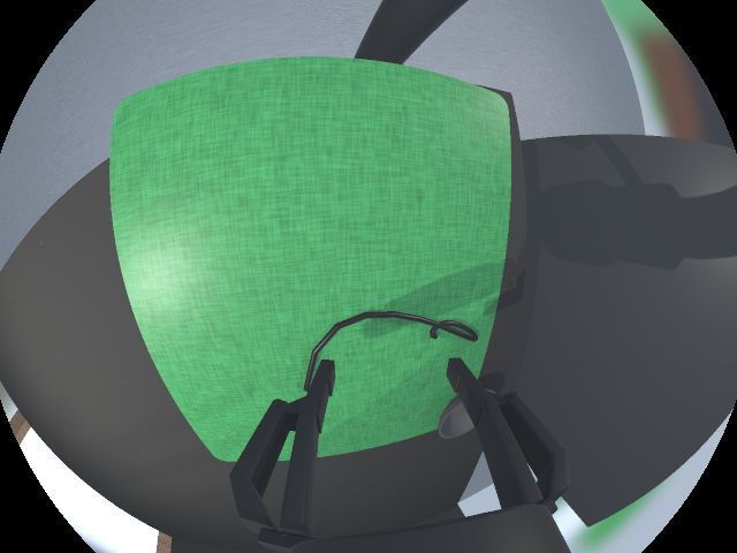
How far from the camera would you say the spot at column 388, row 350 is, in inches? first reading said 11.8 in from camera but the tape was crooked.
7.7
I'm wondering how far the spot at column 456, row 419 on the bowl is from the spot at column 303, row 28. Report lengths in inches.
44.5
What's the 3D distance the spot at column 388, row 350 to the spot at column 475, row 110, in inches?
8.4
